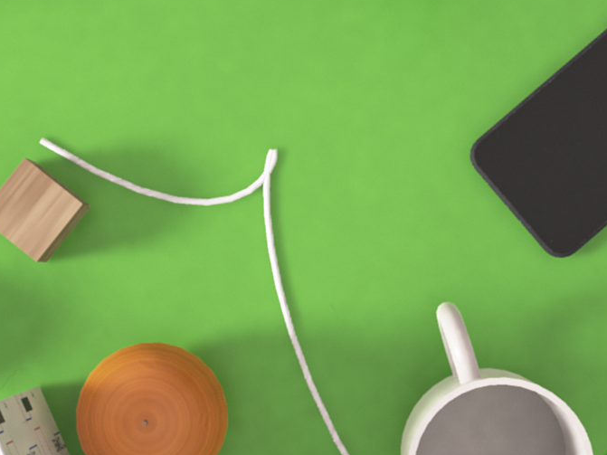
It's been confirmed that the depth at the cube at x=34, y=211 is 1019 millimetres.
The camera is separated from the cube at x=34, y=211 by 1019 millimetres.
